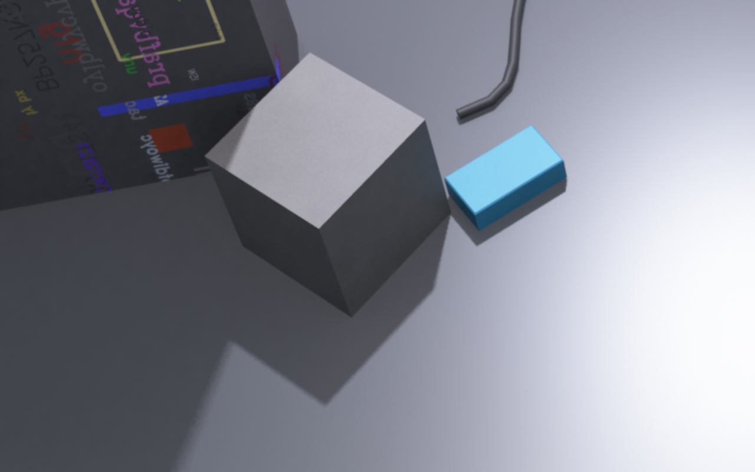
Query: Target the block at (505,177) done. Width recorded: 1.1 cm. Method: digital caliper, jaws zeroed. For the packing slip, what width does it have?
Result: 1.1 cm
